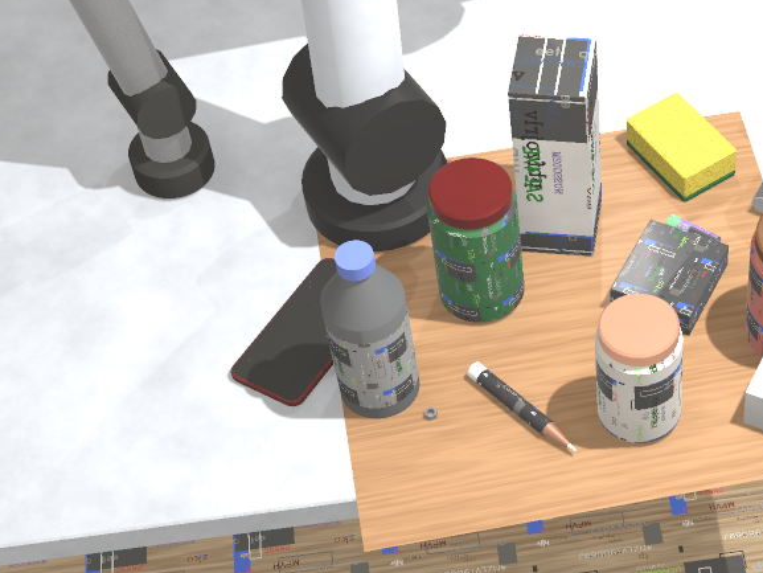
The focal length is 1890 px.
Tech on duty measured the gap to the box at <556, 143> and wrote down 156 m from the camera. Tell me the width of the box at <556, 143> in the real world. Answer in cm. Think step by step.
156 m can't be right, so I'll go by the picture.
Distance ≈ 156.0 cm
Endpoints: (513, 146), (599, 144)
Size in pixels = √((599 - 513)² + (146 - 144)²) = 86 px
Actual size = distance · size in pixels / focal length = 156.0 · 86 / 1890 = 7.1 cm
